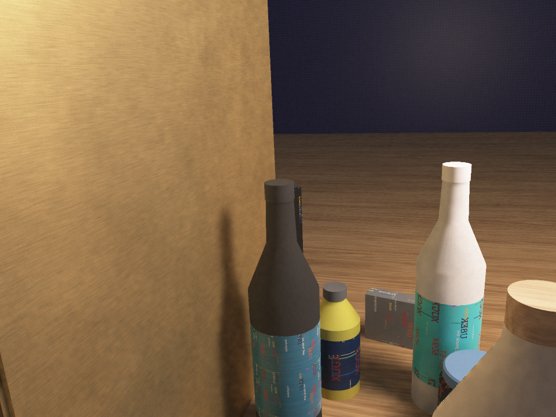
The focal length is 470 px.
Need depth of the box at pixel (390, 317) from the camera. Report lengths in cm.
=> 71 centimeters
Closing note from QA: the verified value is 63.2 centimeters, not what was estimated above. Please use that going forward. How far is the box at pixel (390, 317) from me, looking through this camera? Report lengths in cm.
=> 63.2 centimeters
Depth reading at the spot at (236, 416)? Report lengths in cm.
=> 50.2 centimeters
